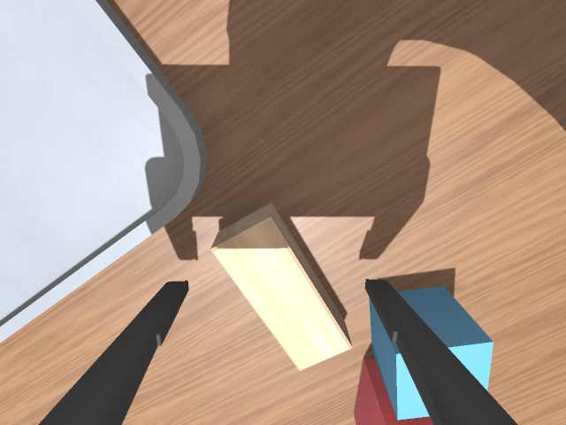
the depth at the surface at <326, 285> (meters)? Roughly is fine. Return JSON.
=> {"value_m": 0.13}
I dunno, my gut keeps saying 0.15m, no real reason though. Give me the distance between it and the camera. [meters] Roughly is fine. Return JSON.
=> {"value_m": 0.13}
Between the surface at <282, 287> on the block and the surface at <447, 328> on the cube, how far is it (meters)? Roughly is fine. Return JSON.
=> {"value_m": 0.06}
